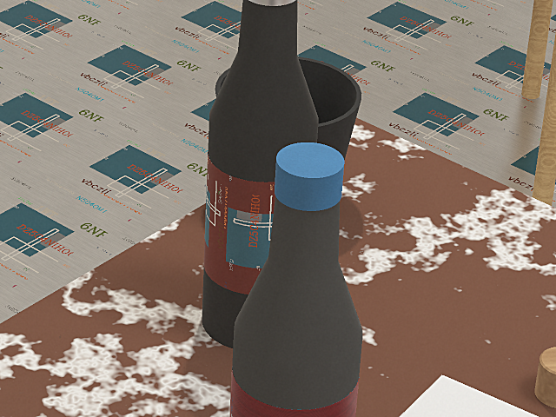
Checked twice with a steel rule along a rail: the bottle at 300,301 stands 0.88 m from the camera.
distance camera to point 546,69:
3.066 m
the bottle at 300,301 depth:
0.88 m
